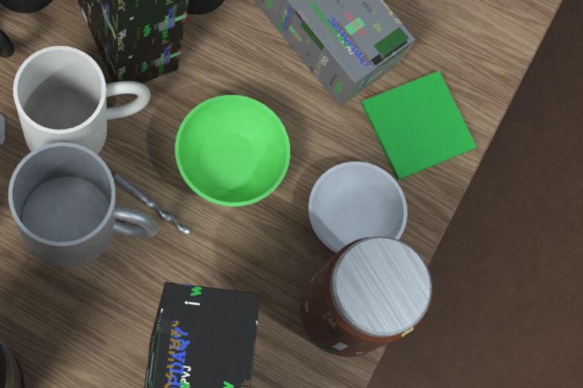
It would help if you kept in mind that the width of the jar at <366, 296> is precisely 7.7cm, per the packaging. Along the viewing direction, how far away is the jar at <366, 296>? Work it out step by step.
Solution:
True size = 7.7 cm (as stated)
Opposite edges: (329, 260), (403, 336)
Size in pixels = √((403 - 329)² + (336 - 260)²) = 106 px
Focal length ≈ 1140 px
Depth = focal length · true size / size in pixels = 1140 · 7.7 / 106 = 82.8 cm
